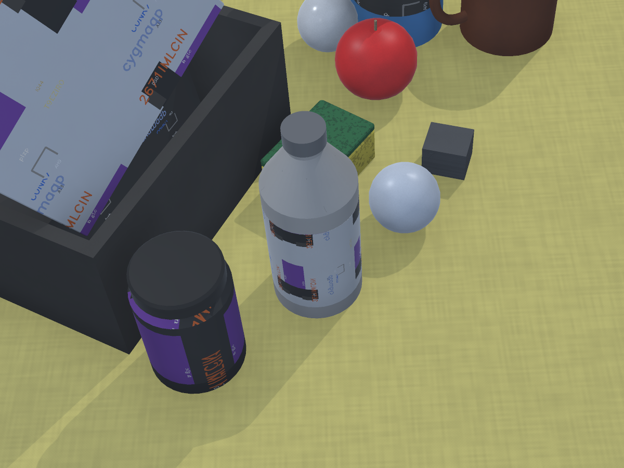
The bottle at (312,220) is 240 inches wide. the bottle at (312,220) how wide About 3 inches, going by the photo. Is 240 inches a typo?
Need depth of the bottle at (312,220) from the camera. 27 inches.
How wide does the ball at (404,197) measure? 2 inches.
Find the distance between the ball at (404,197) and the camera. 31 inches.
